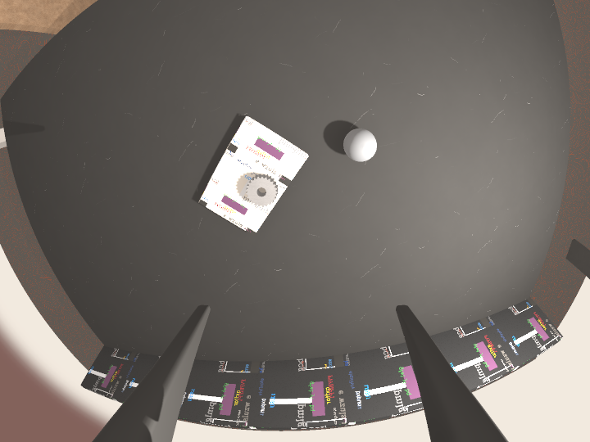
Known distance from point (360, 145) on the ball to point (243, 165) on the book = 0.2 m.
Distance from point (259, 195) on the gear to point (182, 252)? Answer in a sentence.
Going straight from point (259, 195) on the gear to point (182, 252) covers 0.247 m.

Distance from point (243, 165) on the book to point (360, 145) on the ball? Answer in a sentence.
A straight line from point (360, 145) on the ball to point (243, 165) on the book would be 0.2 m long.

